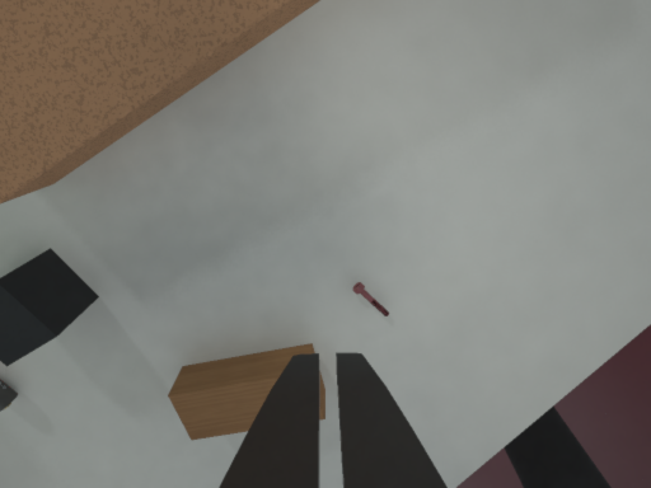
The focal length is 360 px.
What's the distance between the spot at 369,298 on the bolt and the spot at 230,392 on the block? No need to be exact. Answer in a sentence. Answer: Going straight from the spot at 369,298 on the bolt to the spot at 230,392 on the block covers 3in.
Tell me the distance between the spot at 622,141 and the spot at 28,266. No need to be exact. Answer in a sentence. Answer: The straight-line distance between the spot at 622,141 and the spot at 28,266 is 10in.
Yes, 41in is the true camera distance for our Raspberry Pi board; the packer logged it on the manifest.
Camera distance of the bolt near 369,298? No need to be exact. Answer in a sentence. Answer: Relative to the camera, the bolt near 369,298 sits at a depth of 7in.
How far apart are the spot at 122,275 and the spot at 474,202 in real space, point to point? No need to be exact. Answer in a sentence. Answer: The distance from the spot at 122,275 to the spot at 474,202 is 7in.
